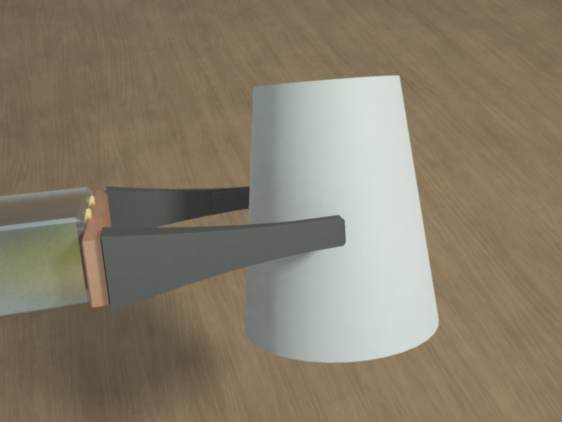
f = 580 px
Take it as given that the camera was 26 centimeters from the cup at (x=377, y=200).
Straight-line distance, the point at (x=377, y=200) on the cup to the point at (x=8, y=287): 15.5 centimeters.
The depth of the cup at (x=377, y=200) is 26 centimeters.
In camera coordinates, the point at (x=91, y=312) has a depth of 54.7 centimeters.
